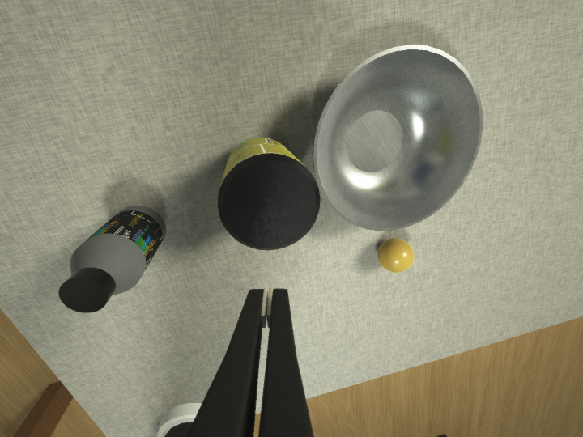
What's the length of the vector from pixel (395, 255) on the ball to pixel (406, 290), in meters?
About 0.106 meters.
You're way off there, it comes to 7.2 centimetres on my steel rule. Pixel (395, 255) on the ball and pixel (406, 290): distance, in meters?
0.072 meters.
